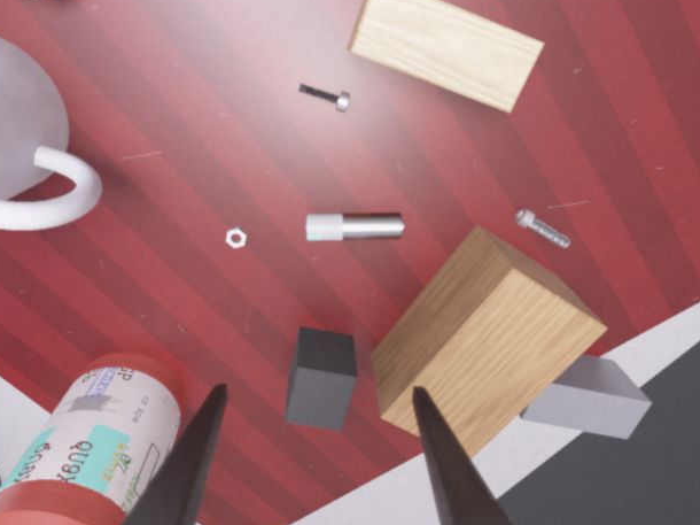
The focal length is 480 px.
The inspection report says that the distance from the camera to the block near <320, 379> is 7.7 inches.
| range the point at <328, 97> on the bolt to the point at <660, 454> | 46 inches |
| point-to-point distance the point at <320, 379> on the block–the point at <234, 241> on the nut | 2.7 inches |
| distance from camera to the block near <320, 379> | 7.7 inches |
